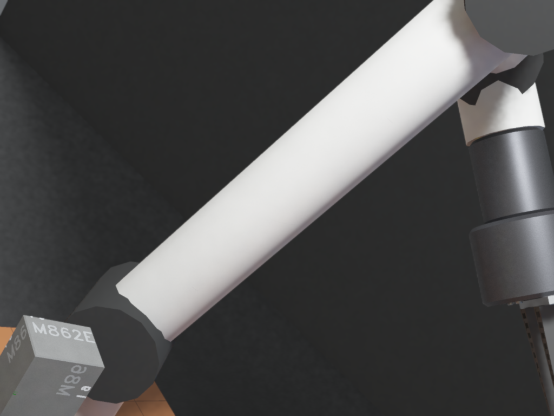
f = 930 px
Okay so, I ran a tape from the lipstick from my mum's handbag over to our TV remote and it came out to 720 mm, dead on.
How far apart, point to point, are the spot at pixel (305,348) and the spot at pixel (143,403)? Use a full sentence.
The distance from the spot at pixel (305,348) to the spot at pixel (143,403) is 2325 mm.
